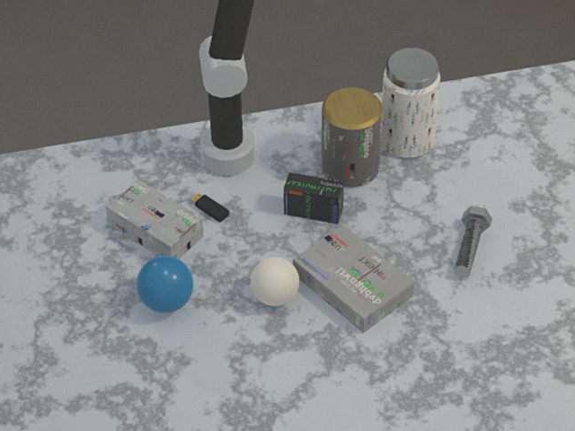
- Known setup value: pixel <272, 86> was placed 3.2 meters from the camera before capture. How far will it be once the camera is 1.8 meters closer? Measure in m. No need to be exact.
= 1.4
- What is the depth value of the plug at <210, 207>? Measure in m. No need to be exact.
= 1.8
